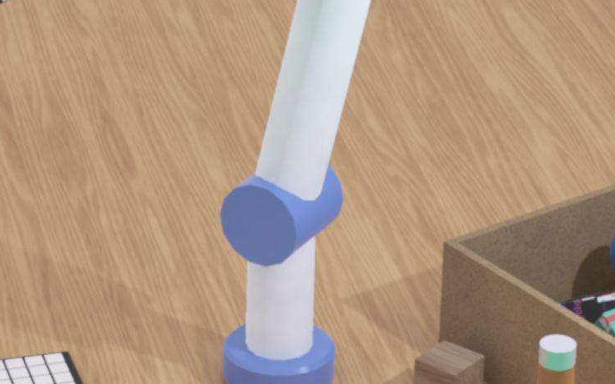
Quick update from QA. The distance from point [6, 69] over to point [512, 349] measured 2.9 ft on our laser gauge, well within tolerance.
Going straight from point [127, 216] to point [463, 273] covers 1.5 ft.
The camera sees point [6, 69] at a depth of 11.7 ft.
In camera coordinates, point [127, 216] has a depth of 10.7 ft.
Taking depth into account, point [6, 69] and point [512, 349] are 2.9 ft apart.
